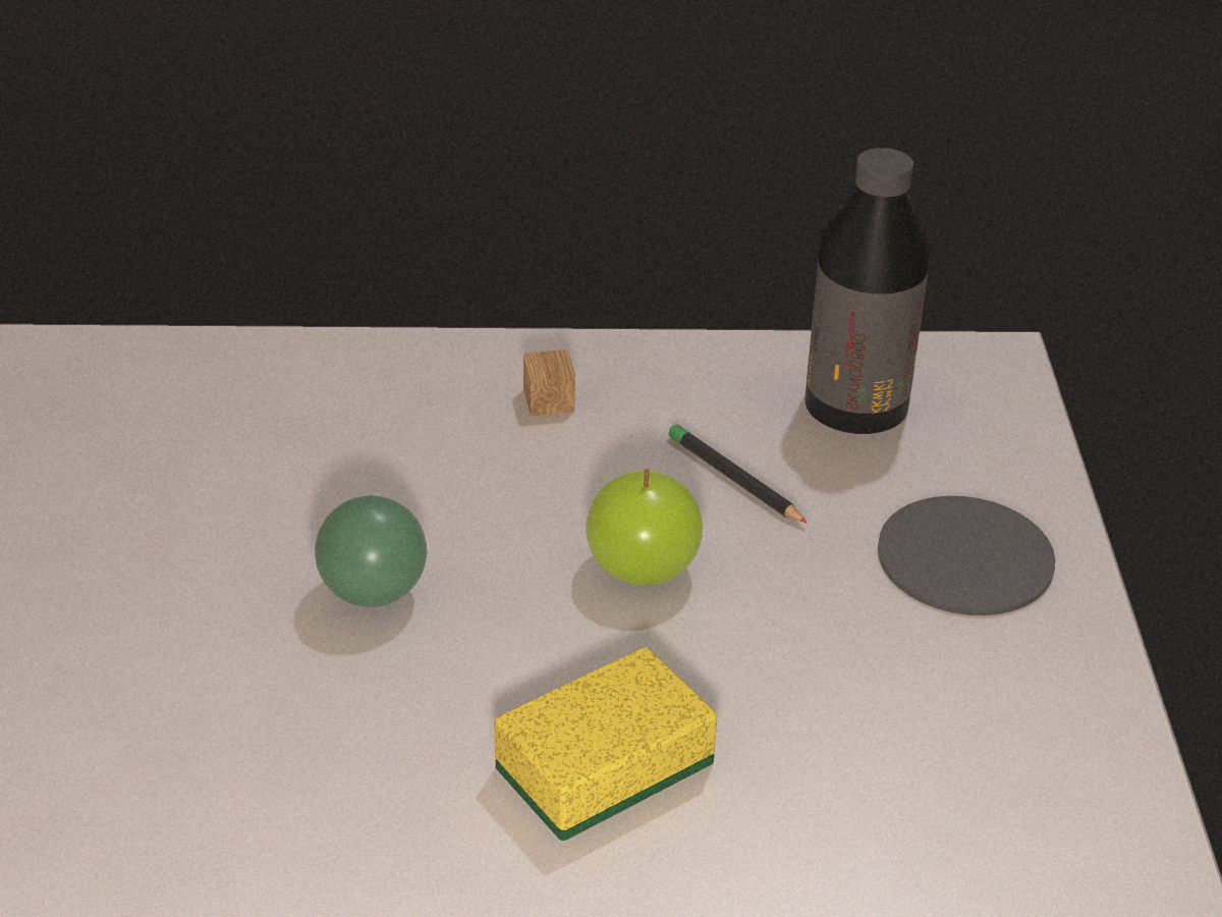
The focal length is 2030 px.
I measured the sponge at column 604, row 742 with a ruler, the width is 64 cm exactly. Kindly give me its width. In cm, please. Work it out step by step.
64 cm can't be right, so I'll go by the picture.
Distance from the camera ≈ 93.9 cm
Edges: (575, 679), (637, 802)
Size in the image = √((637 − 575)² + (802 − 679)²) = 138 px
True size = distance from the camera × size in the image ÷ focal length = 93.9 × 138 ÷ 2030 = 6.4 cm
